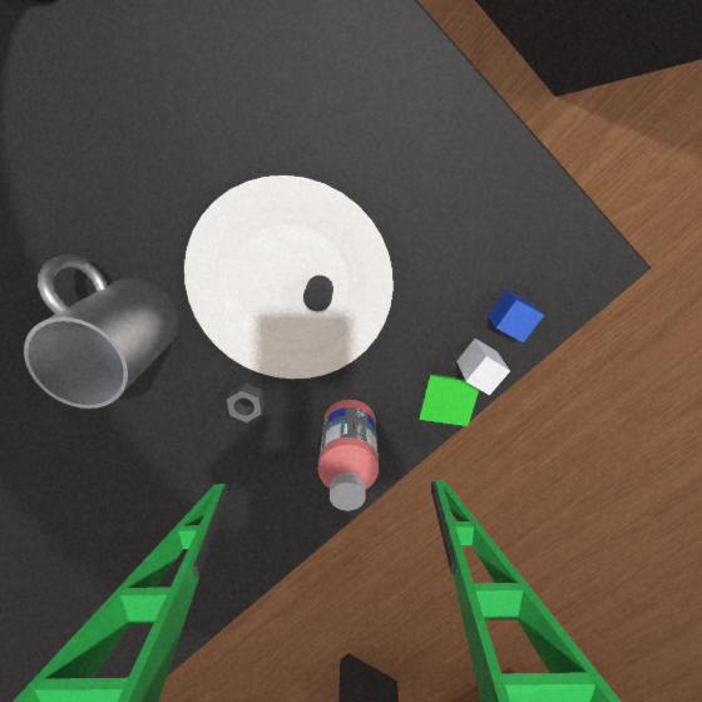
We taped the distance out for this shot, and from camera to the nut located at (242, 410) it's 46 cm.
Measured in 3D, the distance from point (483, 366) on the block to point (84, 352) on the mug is 35 cm.
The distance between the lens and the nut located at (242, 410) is 46 cm.
